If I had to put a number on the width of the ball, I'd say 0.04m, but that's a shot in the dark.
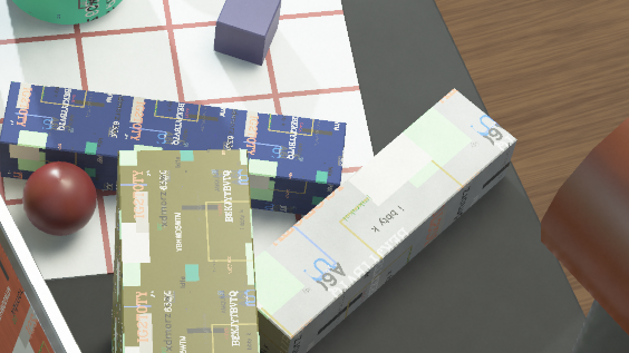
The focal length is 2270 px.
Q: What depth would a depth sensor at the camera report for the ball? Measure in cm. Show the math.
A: Actual size ≈ 4.2 cm
Edge pixels: (22, 198), (96, 198)
Size in pixels = 96 - 22 = 74 px
Distance from the camera = focal length × actual size / size in pixels = 2270 × 4.2 / 74 = 128.8 cm
